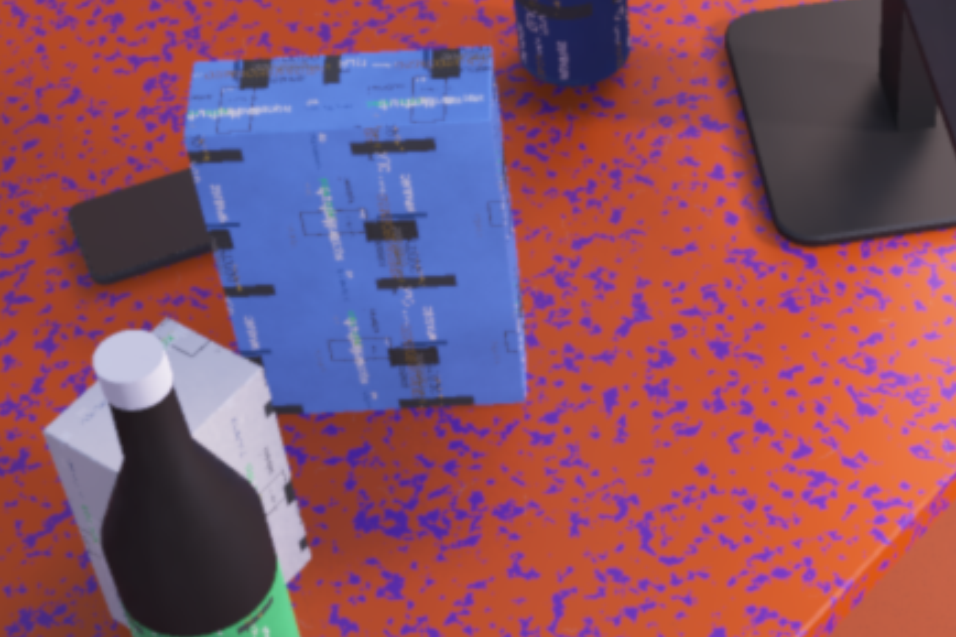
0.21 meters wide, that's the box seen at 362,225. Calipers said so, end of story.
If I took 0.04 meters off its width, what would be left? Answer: 0.17 meters
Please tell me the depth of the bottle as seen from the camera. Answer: 1.38 meters
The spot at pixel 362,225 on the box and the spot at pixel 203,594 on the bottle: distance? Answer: 0.35 meters
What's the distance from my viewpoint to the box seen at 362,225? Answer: 1.63 meters
